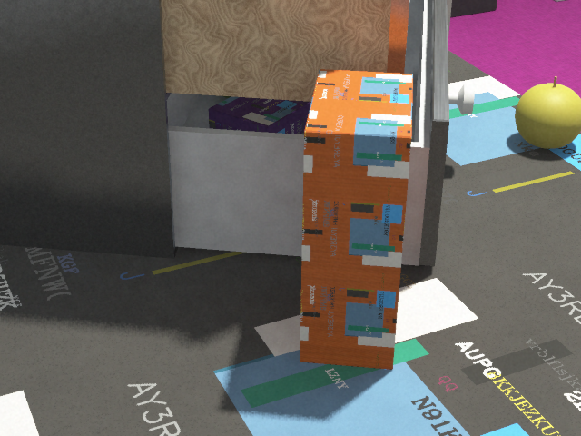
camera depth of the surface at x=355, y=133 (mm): 580
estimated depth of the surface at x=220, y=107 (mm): 936
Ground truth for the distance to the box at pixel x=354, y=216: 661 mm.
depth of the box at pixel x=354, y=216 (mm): 661
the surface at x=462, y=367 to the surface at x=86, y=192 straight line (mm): 337
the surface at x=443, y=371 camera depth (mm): 723
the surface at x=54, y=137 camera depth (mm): 802
